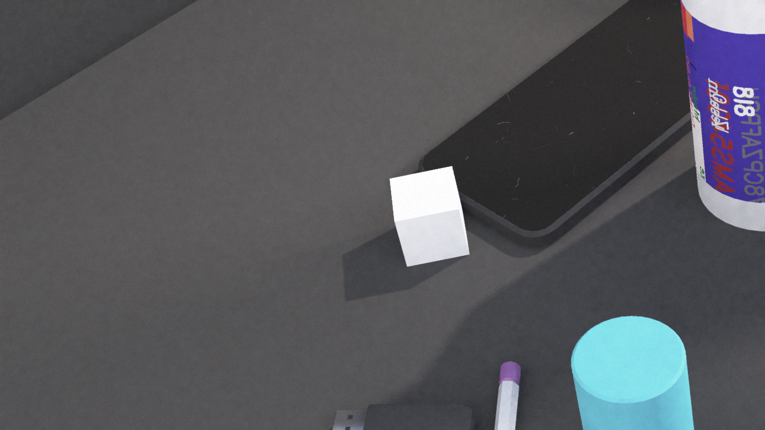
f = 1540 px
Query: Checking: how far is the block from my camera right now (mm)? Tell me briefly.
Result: Seen from the camera, the block lies at a depth of 588 mm.
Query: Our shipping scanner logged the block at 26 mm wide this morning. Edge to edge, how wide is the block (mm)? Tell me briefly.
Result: The block has a width of 26 mm.
